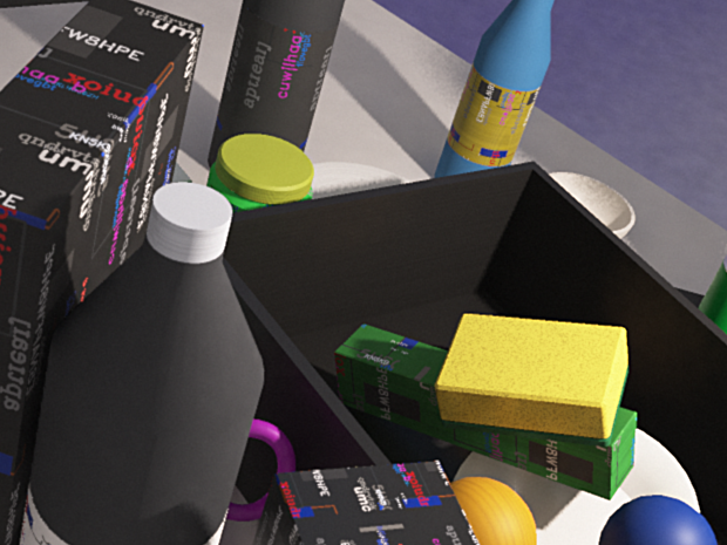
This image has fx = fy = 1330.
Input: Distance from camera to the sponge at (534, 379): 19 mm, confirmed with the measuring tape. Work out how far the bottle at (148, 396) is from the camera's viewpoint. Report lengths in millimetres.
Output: 510 mm, roughly.
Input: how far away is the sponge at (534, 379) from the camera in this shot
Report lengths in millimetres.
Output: About 768 mm, going by the photo. Is 19 mm a typo?
